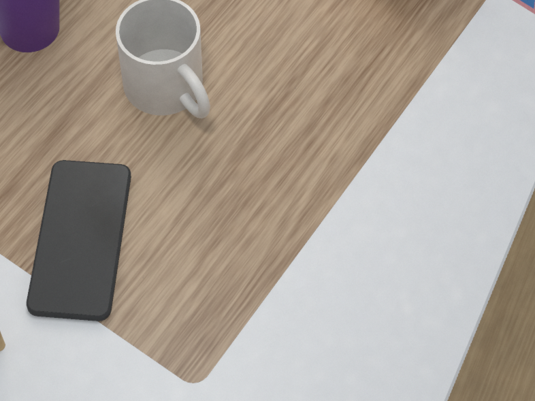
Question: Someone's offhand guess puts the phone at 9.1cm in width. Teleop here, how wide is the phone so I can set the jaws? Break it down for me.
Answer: Distance ≈ 104.5 cm
Endpoints: (39, 234), (120, 246)
Apparent span = sqrt((120 - 39)^2 + (246 - 234)^2) = 82 px
Focal length ≈ 1270 px
True span = distance * apparent span / focal length = 104.5 * 82 / 1270 = 6.7 cm
